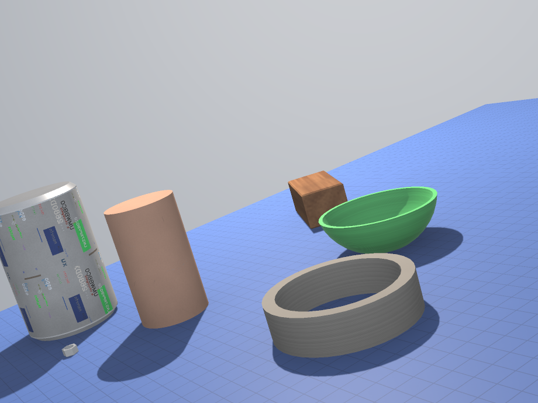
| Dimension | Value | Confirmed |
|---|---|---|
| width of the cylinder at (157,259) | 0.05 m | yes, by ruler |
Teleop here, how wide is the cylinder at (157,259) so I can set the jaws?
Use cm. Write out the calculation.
True size ≈ 5.0 cm, as given
No estimate is needed, so the answer is 5.0 cm.
